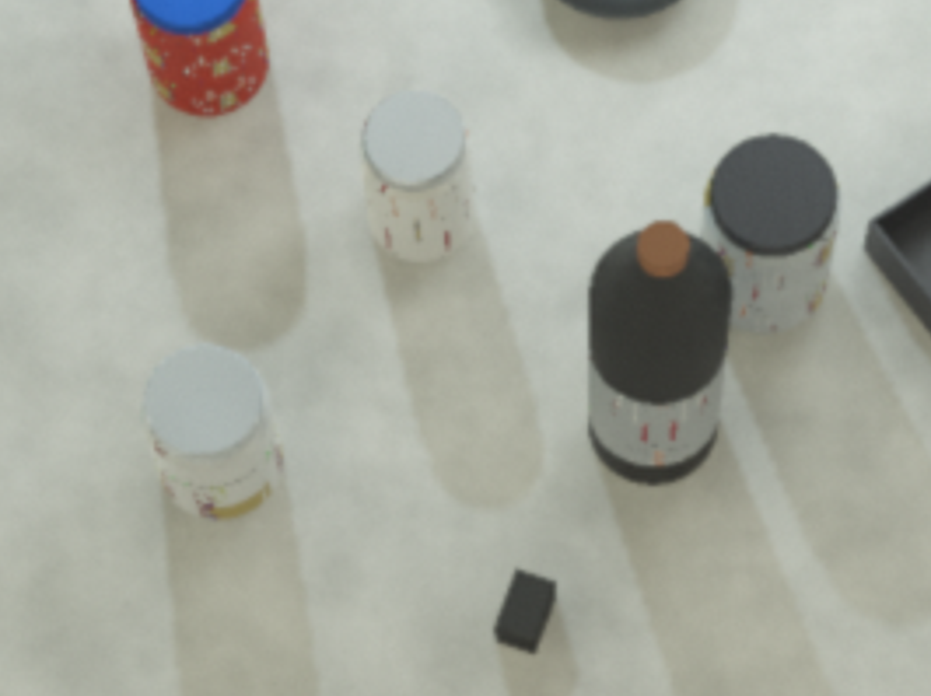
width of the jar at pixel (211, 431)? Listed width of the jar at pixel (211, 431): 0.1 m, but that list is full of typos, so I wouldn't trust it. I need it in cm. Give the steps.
Distance ≈ 222.4 cm
Edges: (152, 452), (271, 412)
Size in the image = √((271 − 152)² + (452 − 412)²) = 126 px
Focal length ≈ 3460 px
Physical size = distance × size in the image ÷ focal length = 222.4 × 126 ÷ 3460 = 8.1 cm
